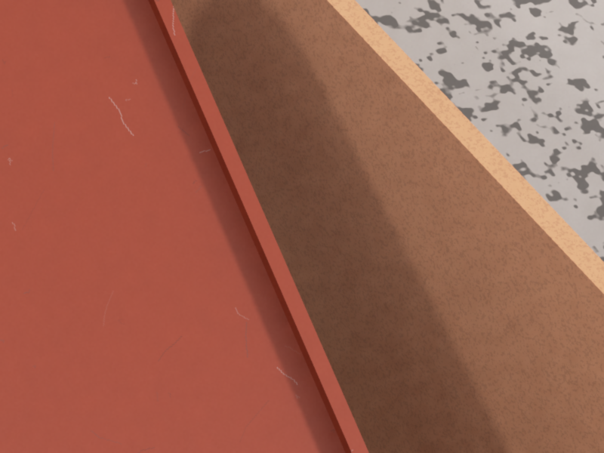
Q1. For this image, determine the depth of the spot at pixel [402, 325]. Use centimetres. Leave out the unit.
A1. 51

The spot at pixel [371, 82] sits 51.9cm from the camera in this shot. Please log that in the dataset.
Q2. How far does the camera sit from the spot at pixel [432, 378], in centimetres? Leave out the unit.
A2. 54.8

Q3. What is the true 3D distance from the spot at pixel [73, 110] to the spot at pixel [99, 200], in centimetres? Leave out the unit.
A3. 2.3

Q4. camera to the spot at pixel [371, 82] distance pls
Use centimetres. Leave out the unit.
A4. 51.9

